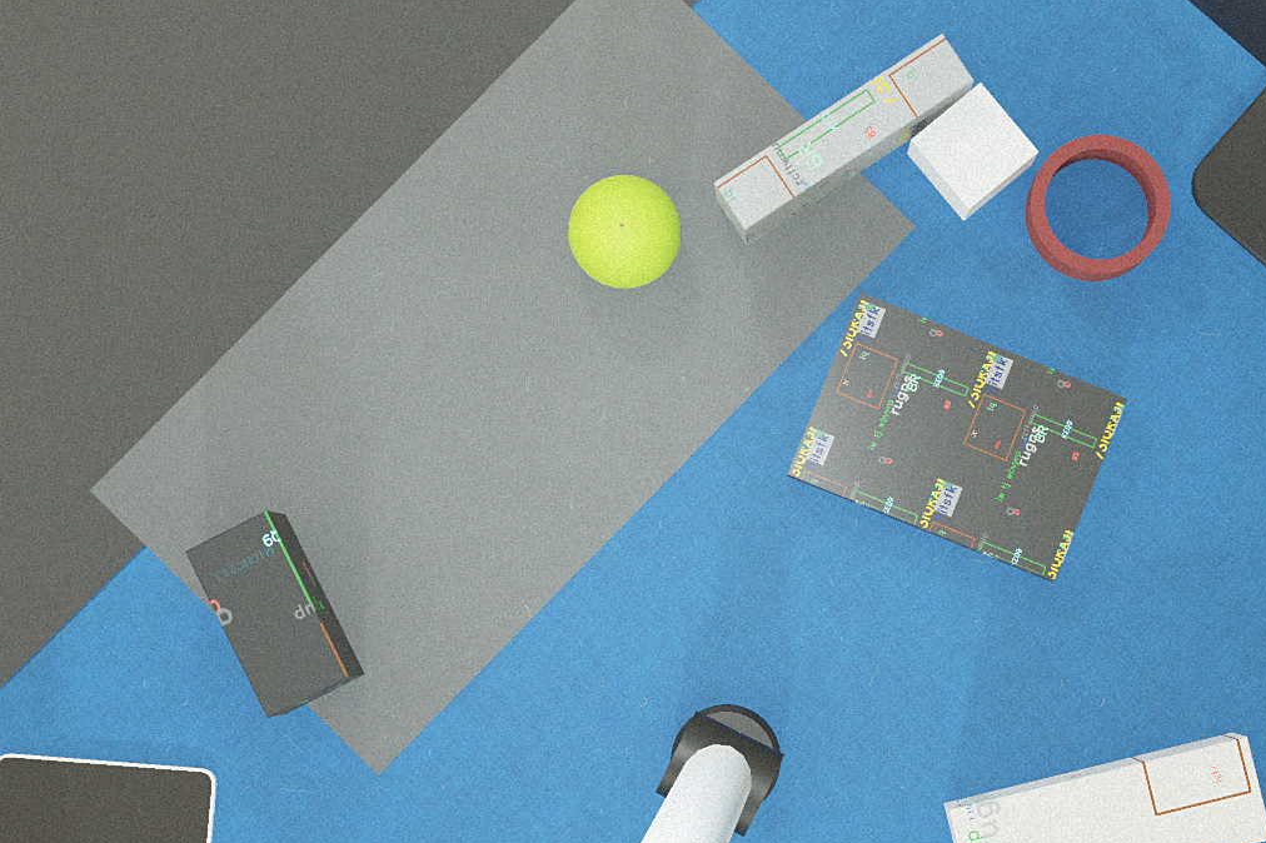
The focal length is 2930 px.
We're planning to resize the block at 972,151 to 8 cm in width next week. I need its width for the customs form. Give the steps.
Distance ~ 198.2 cm
Edges: (933, 183), (1010, 119)
Size in pixels = sqrt((1010 - 933)**2 + (183 - 119)**2) = 100 px
True size = distance * size in pixels / focal length = 198.2 * 100 / 2930 = 6.8 cm
